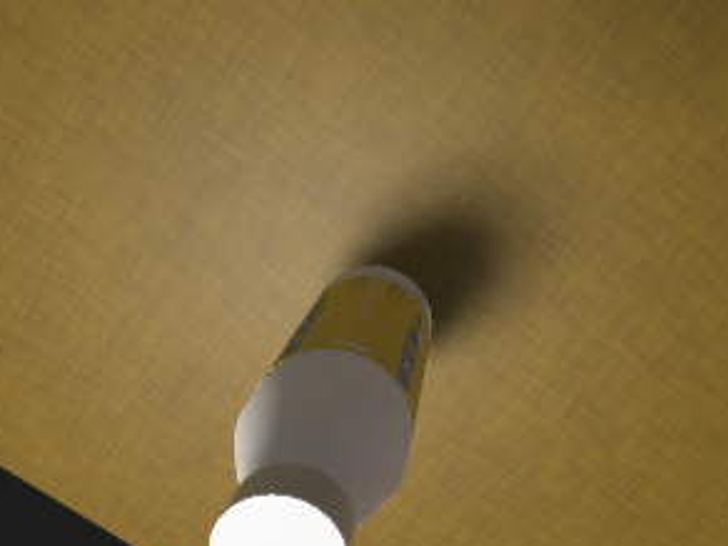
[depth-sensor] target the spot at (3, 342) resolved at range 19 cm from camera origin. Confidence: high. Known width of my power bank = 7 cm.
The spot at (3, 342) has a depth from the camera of 19 cm.
